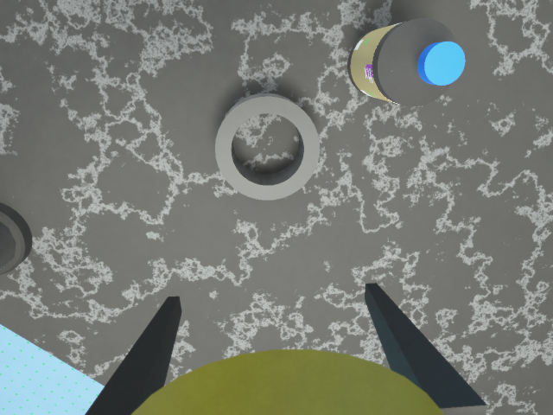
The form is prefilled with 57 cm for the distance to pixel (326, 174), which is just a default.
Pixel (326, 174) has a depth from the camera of 47.9 cm.
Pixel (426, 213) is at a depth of 50.4 cm.
